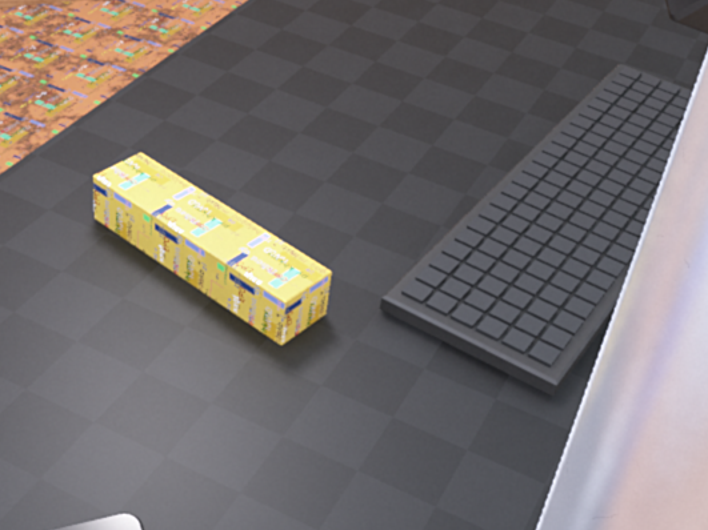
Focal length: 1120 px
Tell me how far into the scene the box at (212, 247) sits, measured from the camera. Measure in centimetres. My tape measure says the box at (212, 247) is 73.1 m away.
Roughly 73.1 cm. The 73.1 m figure must have the wrong number or unit.
